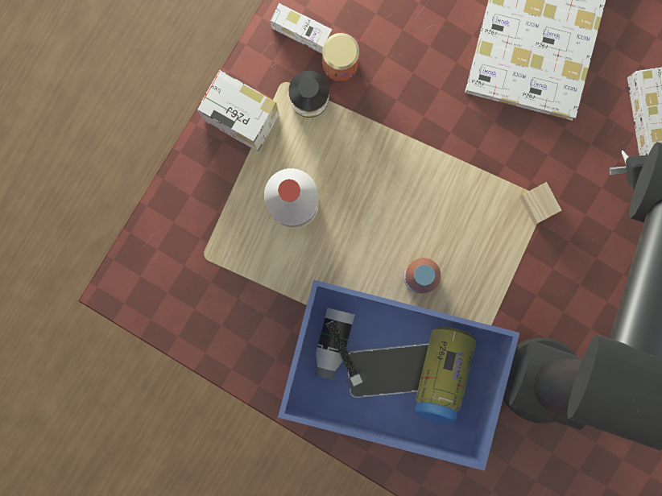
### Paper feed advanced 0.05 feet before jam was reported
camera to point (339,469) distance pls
About 11.2 feet from the camera.

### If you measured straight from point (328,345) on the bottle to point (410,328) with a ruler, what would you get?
approx 0.4 feet

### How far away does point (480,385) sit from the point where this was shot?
It's roughly 8.4 feet from the lens.

